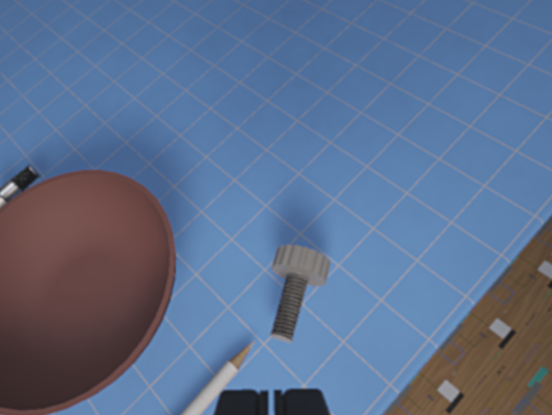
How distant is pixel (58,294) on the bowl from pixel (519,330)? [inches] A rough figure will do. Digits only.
37

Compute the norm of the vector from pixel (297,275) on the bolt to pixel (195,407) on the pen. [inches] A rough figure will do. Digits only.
3

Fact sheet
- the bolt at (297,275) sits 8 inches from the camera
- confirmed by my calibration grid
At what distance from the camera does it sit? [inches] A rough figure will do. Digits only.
8

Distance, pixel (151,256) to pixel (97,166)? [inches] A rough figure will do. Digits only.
3

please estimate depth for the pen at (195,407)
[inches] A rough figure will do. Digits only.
8

